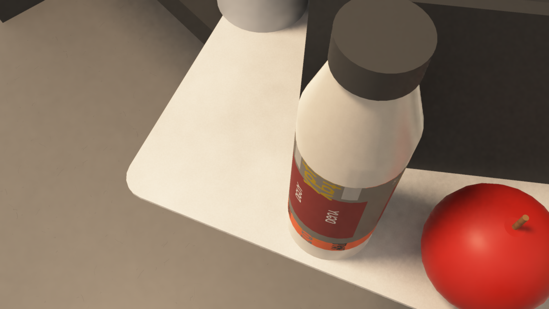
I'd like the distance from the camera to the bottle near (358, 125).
approx. 167 mm

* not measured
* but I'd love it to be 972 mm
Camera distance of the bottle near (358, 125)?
approx. 167 mm

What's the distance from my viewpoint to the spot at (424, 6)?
approx. 188 mm

